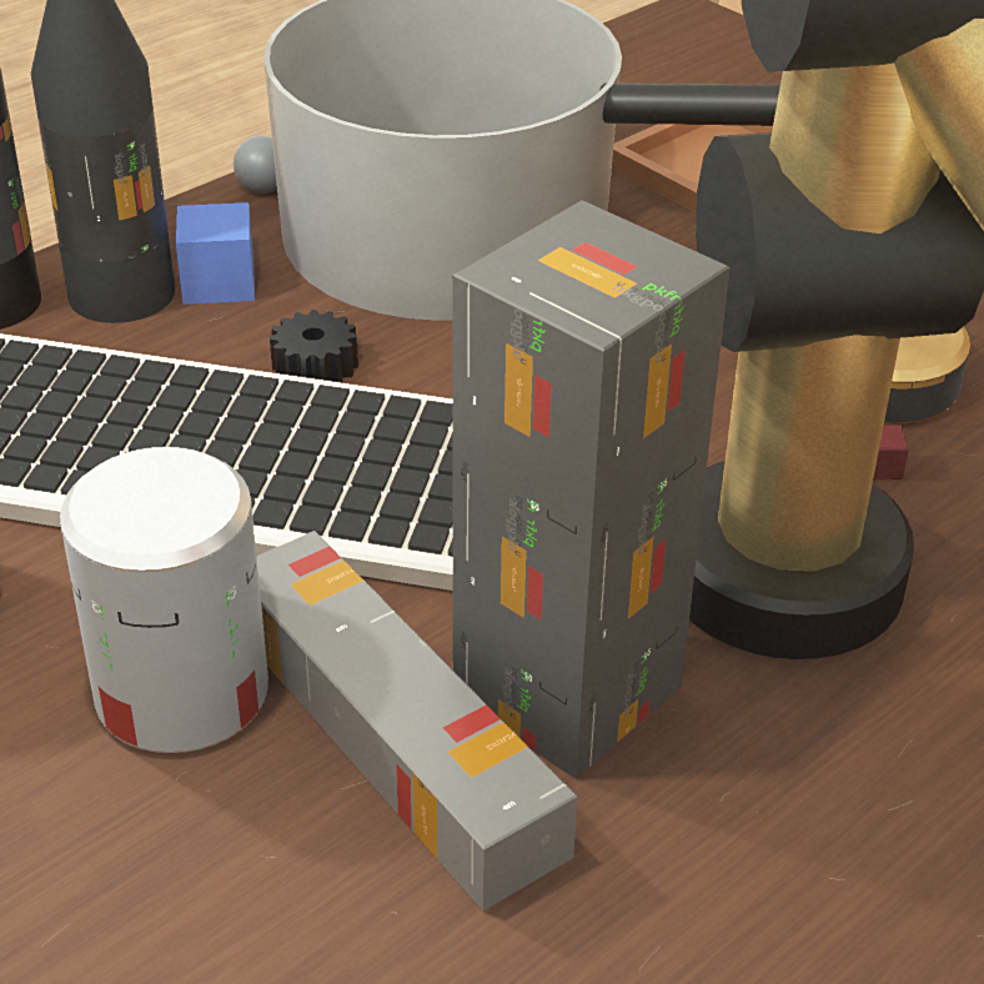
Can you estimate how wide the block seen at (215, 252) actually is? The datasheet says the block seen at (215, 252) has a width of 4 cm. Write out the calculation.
Real size ≈ 4.0 cm (from the question)
No estimate is needed, so the answer is 4.0 cm.
